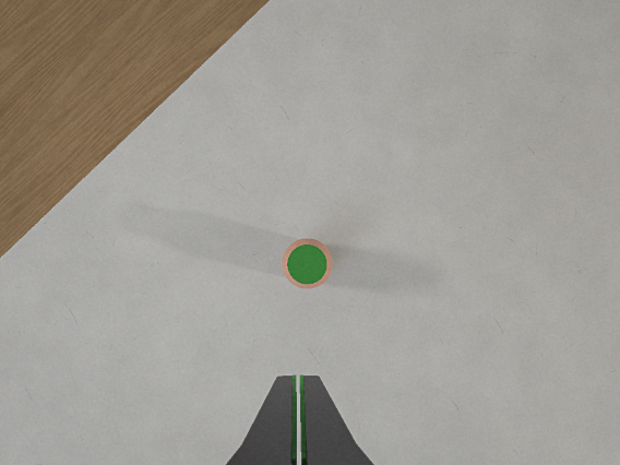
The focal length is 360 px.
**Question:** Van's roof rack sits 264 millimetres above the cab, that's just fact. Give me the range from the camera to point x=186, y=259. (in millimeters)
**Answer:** 397 millimetres

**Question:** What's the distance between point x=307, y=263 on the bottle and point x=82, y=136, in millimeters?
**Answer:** 1291 millimetres

